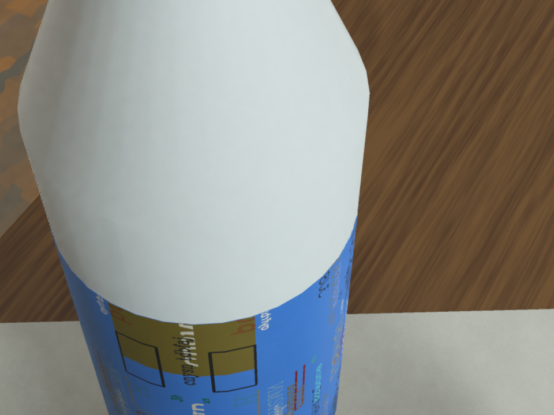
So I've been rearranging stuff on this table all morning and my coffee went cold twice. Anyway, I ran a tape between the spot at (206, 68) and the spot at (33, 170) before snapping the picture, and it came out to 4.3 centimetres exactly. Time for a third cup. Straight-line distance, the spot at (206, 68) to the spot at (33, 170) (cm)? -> 4.3 centimetres
